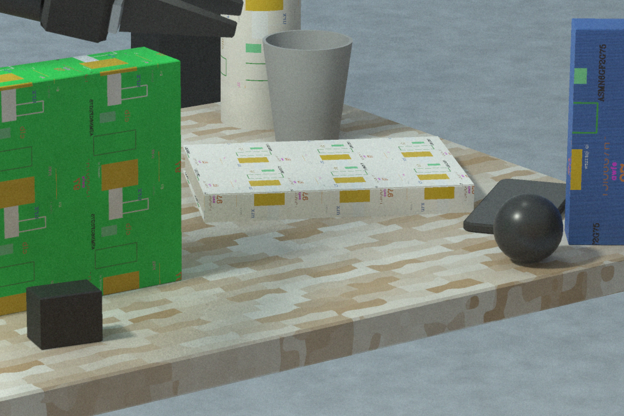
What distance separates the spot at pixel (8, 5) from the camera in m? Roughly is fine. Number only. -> 1.9
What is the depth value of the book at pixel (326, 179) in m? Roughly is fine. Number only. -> 2.5
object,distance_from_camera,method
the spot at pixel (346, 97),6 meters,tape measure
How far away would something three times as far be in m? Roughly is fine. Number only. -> 18
